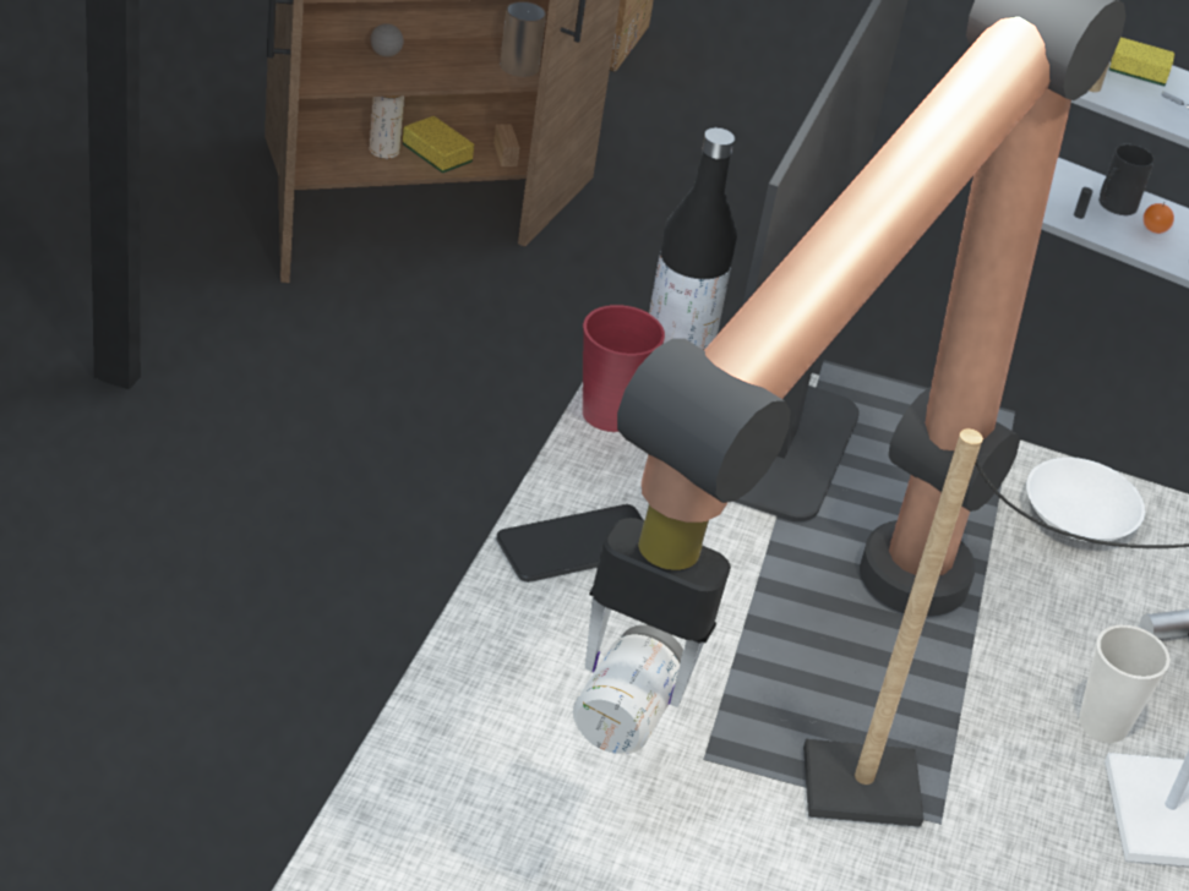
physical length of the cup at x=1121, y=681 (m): 0.11
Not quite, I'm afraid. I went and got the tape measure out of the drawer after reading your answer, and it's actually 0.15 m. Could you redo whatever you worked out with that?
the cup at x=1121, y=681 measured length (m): 0.15
